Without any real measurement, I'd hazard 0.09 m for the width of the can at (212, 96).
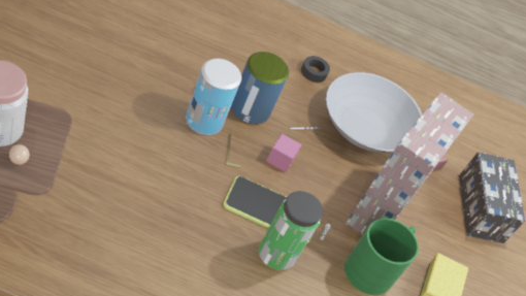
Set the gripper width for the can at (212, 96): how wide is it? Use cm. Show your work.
Depth ≈ 141.5 cm
Endpoints: (194, 90), (231, 103)
Span in the image = √((231 − 194)² + (103 − 90)²) = 39 px
Focal length ≈ 870 px
Physical span = depth × span in the image ÷ focal length = 141.5 × 39 ÷ 870 = 6.3 cm
